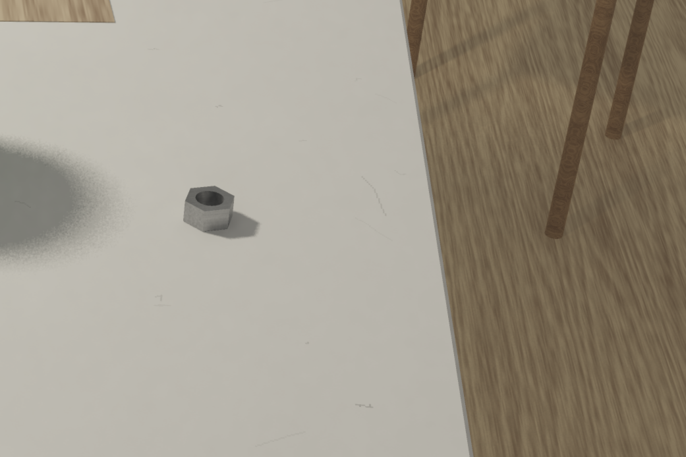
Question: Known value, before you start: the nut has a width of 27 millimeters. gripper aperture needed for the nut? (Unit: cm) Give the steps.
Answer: Physical size ≈ 2.7 cm (from the question)
So the width is 2.7 cm.
